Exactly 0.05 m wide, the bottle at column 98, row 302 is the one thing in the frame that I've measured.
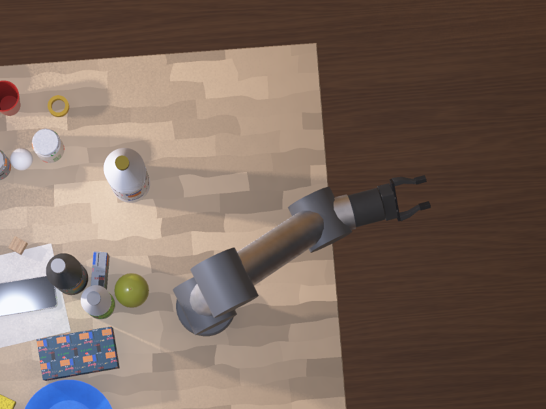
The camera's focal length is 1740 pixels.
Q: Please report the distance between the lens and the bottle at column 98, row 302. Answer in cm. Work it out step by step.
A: True span = 5.0 cm (your figure)
Opposite edges: (87, 312), (108, 292)
Apparent span = √((108 - 87)² + (312 - 292)²) = 29 px
Distance = focal length · true span / apparent span = 1740 · 5.0 / 29 = 300.0 cm
